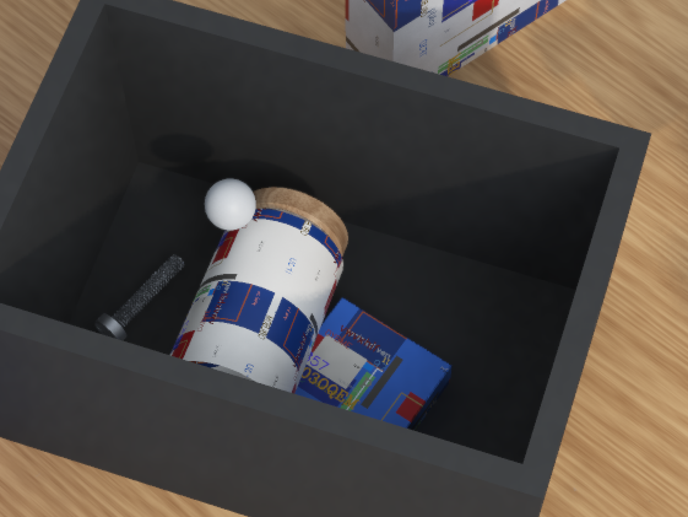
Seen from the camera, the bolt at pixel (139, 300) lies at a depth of 1.05 m.
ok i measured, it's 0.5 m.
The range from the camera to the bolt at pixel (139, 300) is 0.5 m.
